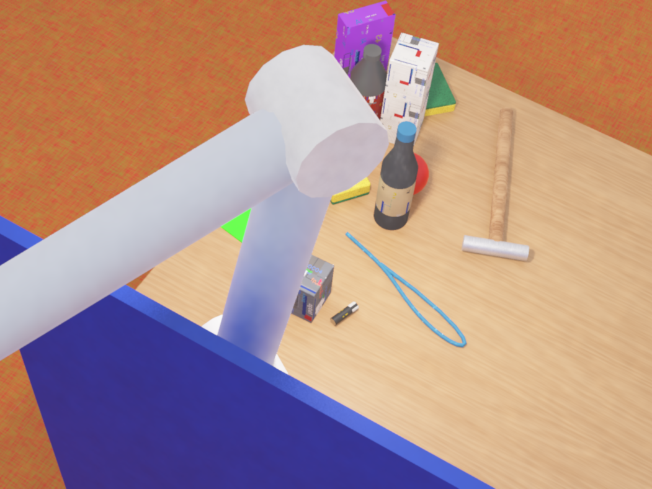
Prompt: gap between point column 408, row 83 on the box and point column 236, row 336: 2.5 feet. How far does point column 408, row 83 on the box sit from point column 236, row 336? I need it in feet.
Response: 2.5

